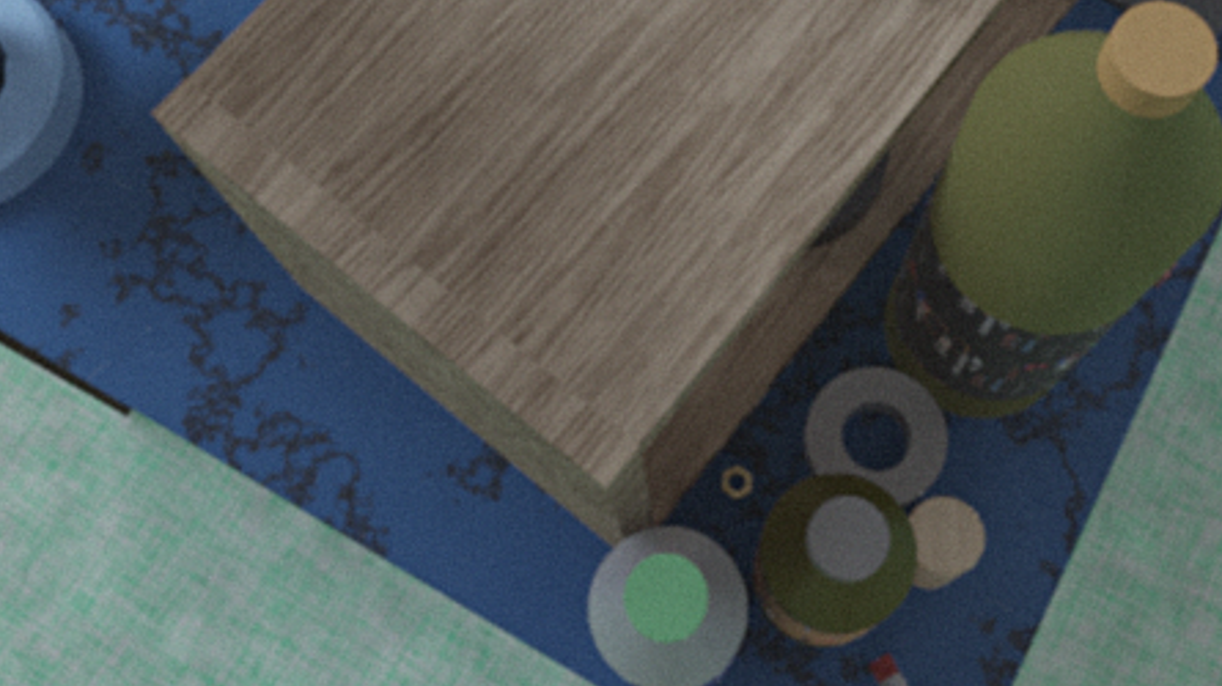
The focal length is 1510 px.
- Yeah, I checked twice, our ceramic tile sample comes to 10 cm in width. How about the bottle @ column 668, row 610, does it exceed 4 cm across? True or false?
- true
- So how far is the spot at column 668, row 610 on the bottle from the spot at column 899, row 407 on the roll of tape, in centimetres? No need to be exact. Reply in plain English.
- Taking depth into account, the spot at column 668, row 610 on the bottle and the spot at column 899, row 407 on the roll of tape are 19 cm apart.
